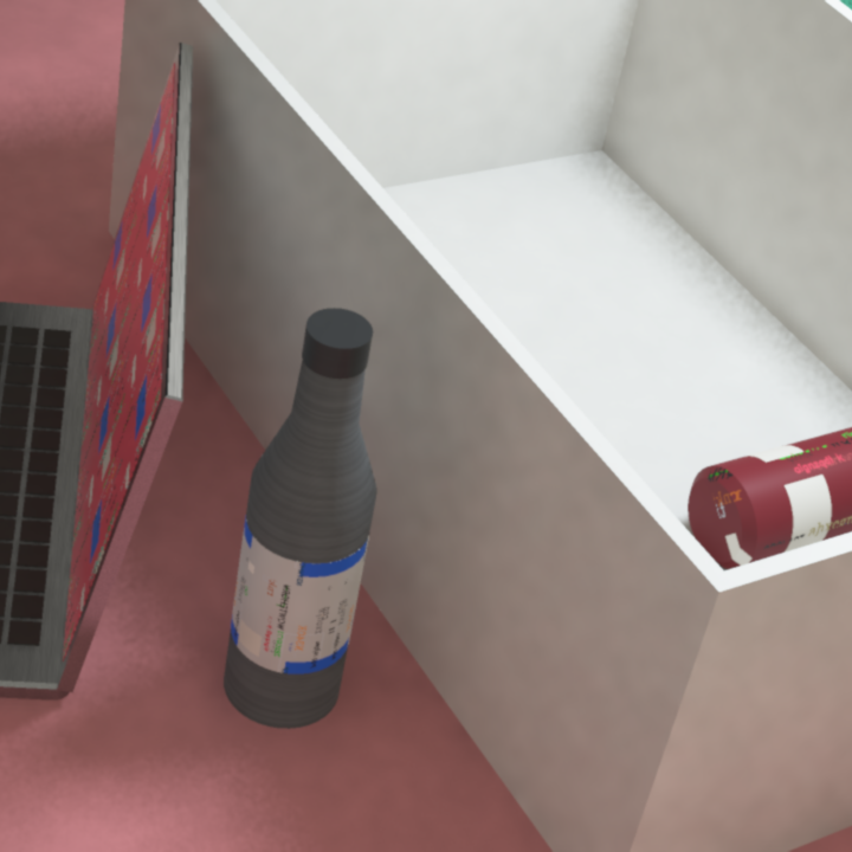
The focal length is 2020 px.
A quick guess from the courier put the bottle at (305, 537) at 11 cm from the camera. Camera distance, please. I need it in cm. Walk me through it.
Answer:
Physical size: about 5.8 cm
Edge pixels: (247, 509), (369, 526)
Size in pixels = sqrt((369 - 247)^2 + (526 - 509)^2) = 123 px
Depth = focal length * physical size / size in pixels = 2020 * 5.8 / 123 = 95.3 cm
